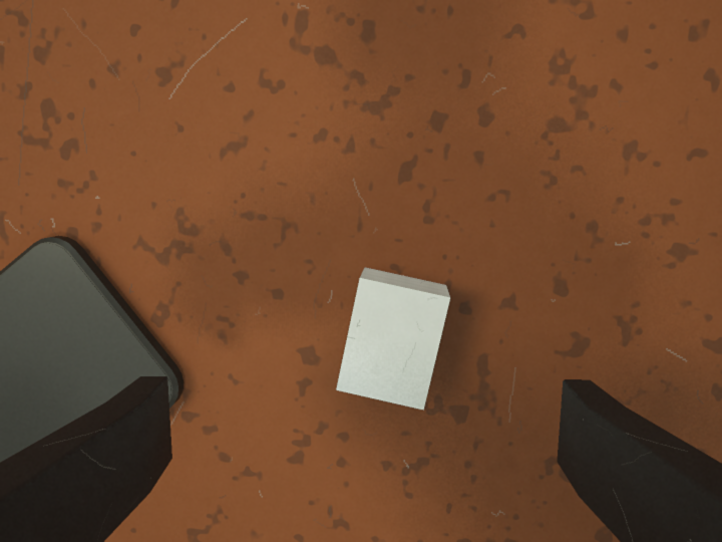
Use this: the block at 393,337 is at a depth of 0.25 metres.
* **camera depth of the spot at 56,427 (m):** 0.288
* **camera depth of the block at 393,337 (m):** 0.25
